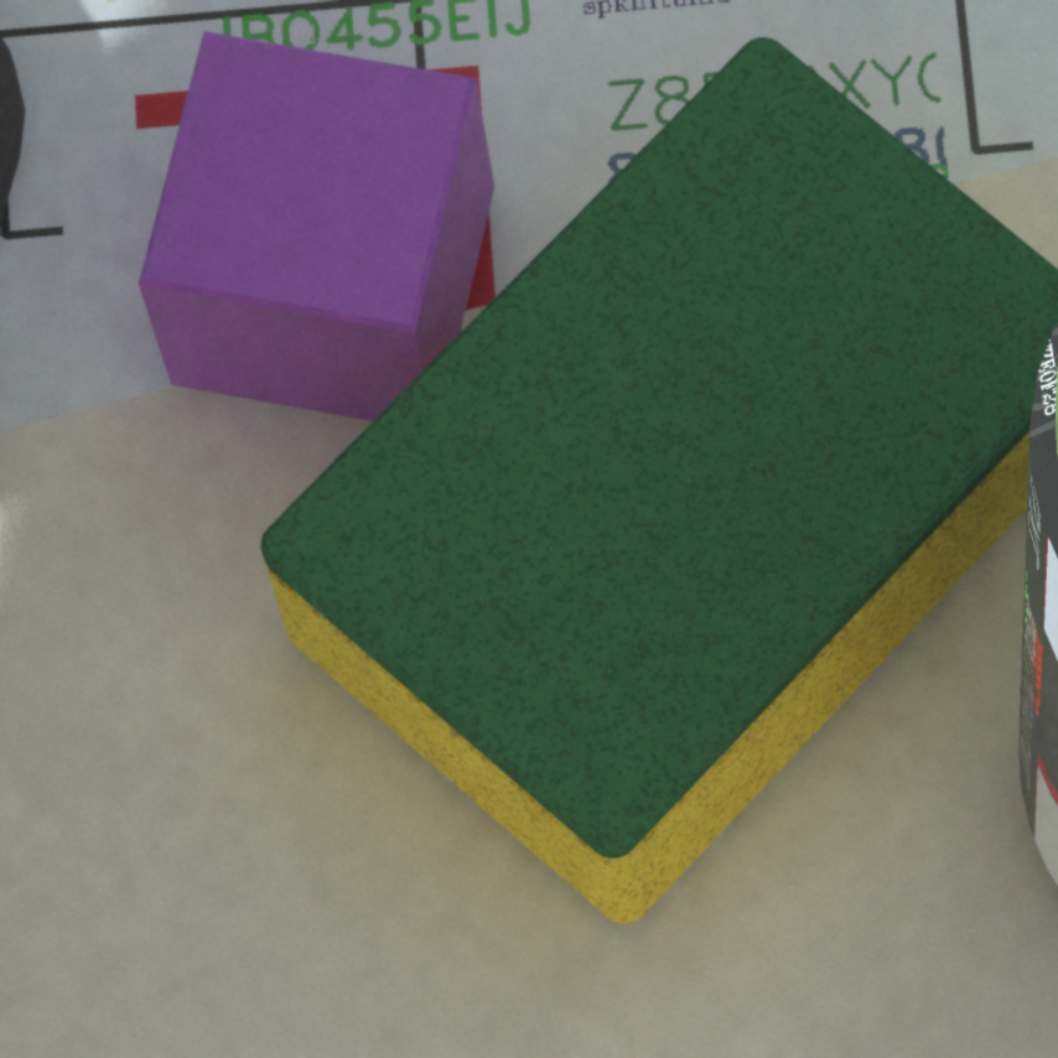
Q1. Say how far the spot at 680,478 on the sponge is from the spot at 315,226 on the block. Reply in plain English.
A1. 6.7 centimetres

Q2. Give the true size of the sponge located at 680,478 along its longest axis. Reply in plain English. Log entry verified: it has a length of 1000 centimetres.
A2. About 11.5 centimetres, going by the photo. Is 1000 centimetres a typo?

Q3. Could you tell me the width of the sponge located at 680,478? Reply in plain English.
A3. Around 7.9 centimetres, I'd say.

